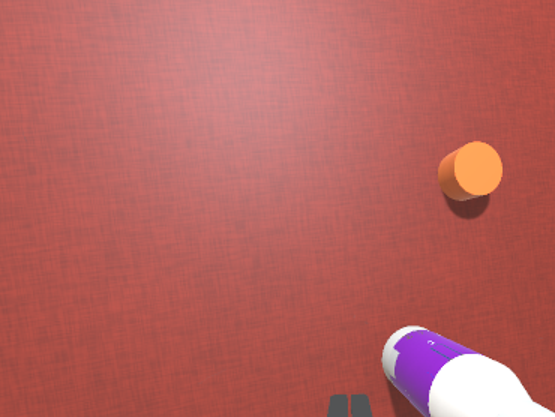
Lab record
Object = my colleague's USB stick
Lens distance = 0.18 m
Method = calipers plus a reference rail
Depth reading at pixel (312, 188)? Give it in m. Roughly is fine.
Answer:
0.26
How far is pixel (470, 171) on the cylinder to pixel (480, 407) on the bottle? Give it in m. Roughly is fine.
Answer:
0.16
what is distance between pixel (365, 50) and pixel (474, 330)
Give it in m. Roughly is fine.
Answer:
0.23
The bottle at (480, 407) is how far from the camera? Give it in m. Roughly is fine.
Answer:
0.13
